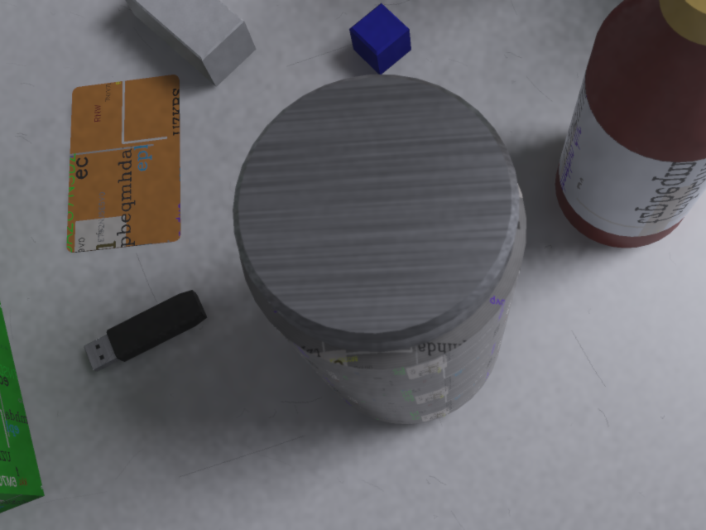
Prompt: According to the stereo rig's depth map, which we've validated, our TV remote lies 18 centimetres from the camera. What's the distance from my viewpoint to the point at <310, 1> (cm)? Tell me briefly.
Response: Measured from the camera, the point at <310, 1> is 40 centimetres away.

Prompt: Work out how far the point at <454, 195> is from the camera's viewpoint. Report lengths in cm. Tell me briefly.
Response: Seen from the camera, the point at <454, 195> lies at a depth of 20 centimetres.

